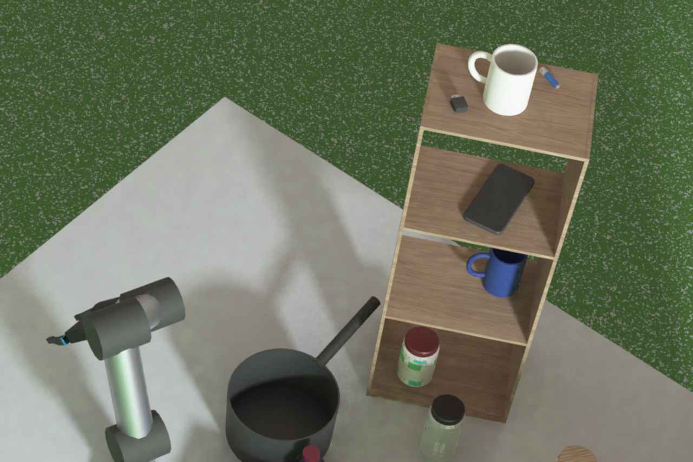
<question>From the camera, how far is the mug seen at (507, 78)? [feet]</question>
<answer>around 8.5 feet</answer>
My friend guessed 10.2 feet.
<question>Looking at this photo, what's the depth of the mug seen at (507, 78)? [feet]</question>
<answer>around 8.5 feet</answer>
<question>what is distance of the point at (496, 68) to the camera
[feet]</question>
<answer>around 8.6 feet</answer>
